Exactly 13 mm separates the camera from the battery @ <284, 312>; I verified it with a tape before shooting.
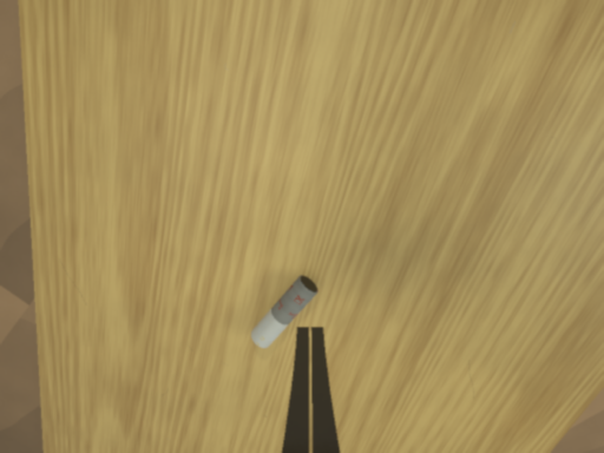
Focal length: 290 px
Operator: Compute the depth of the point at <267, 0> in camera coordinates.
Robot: 131 mm
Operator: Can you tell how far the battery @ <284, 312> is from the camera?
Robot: I think there's been a mix-up: it looks like 169 mm, not 13 mm.
